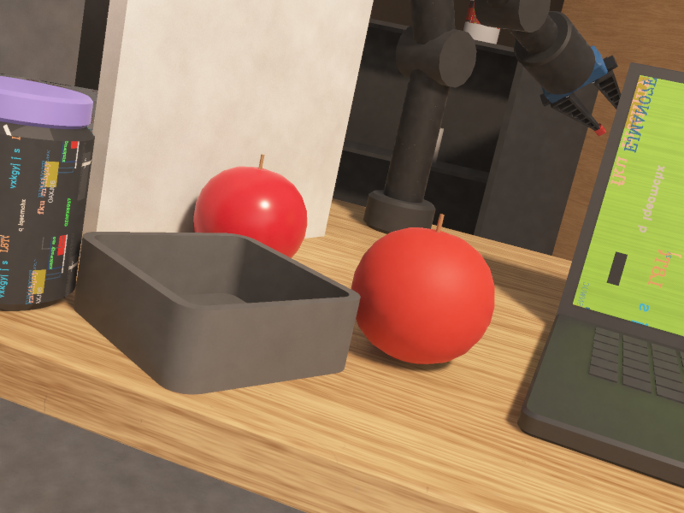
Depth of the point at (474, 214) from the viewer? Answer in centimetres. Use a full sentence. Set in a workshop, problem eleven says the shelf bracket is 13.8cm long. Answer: Relative to the camera, the point at (474, 214) sits at a depth of 212.6 cm.
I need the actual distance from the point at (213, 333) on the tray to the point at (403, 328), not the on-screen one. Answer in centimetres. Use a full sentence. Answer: The 3D distance between the point at (213, 333) on the tray and the point at (403, 328) comes to 11.1 cm.
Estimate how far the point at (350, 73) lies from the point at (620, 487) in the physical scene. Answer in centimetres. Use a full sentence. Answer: The segment joining the point at (620, 487) and the point at (350, 73) has a length of 43.4 cm.
